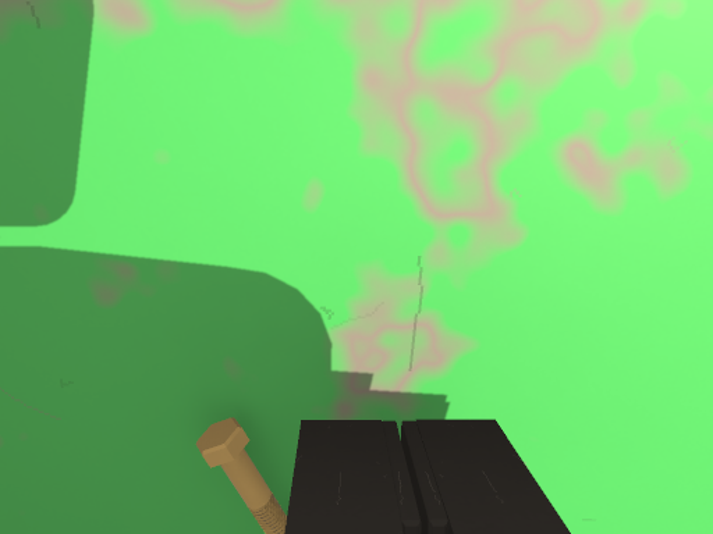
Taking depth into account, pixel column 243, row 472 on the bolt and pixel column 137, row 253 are 4.2 centimetres apart.
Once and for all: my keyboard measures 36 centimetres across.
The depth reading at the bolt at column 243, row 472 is 11.1 centimetres.
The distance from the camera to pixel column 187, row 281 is 10.1 centimetres.
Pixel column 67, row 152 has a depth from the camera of 9.2 centimetres.
